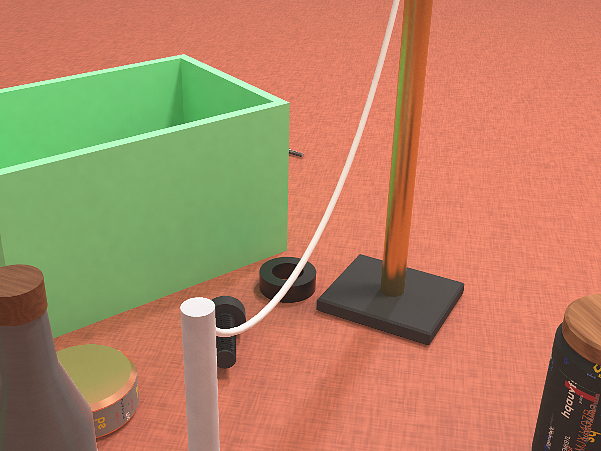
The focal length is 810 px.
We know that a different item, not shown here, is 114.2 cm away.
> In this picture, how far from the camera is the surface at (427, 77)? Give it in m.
1.431 metres.
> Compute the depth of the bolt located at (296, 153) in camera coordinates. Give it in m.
1.111 metres.
